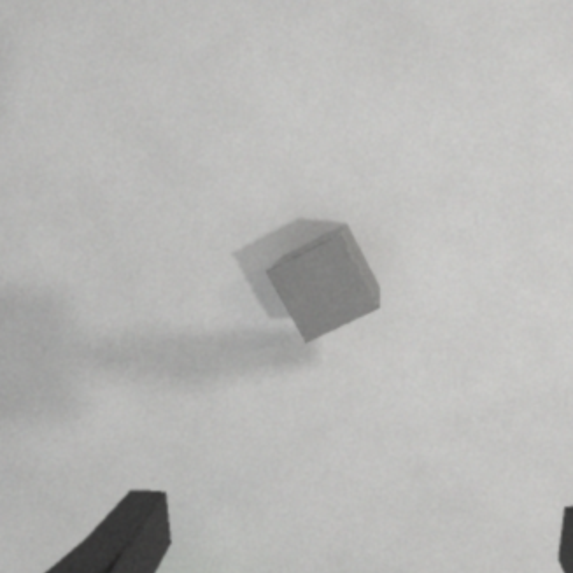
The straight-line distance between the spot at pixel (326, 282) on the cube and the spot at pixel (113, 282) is 0.122 meters.
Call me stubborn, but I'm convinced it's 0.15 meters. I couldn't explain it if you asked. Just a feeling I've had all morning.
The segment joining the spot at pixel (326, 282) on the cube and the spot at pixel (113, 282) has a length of 0.122 meters.
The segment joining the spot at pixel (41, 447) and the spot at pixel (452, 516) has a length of 0.236 meters.
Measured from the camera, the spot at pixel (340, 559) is 0.287 meters away.
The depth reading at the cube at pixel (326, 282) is 0.21 meters.
